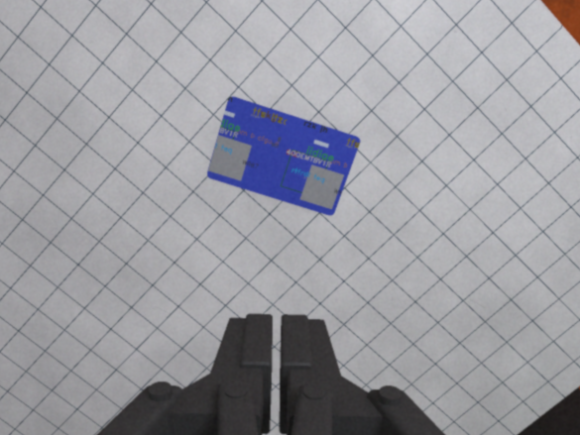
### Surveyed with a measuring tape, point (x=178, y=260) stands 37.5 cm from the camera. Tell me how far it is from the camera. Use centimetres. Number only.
37.5

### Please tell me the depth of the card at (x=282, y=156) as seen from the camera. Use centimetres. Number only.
35.4

